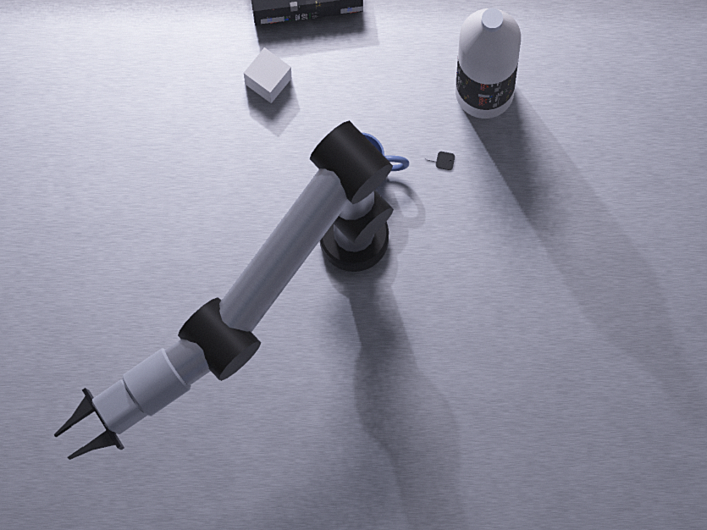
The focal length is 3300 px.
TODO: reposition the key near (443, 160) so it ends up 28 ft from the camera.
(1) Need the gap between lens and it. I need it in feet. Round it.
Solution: Approximately 16 ft.
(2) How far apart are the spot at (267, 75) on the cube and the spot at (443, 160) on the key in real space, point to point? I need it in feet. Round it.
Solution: Approximately 1 ft.
